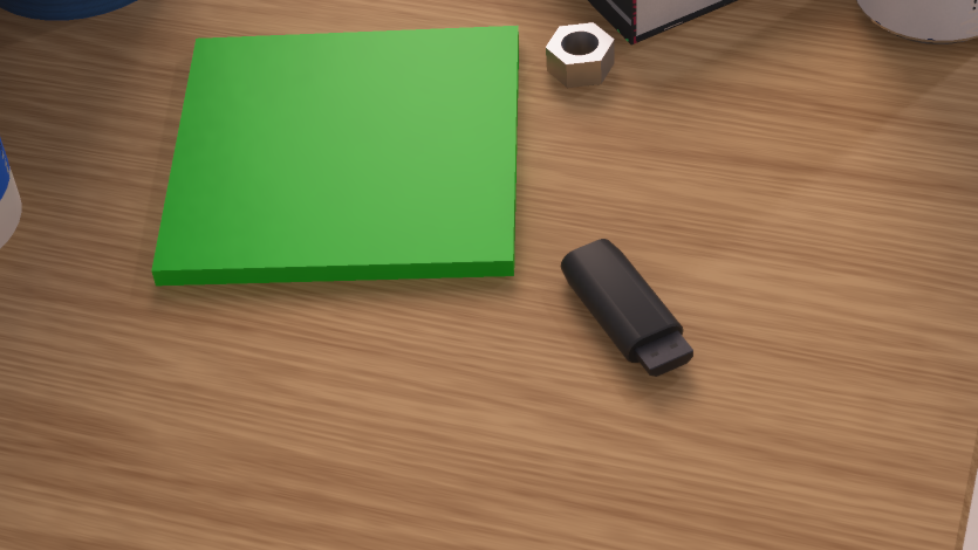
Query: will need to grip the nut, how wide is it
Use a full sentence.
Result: In reality, the nut is 2.2 centimetres wide.
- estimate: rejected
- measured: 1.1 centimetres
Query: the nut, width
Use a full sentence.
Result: The nut measures 1.1 centimetres across.
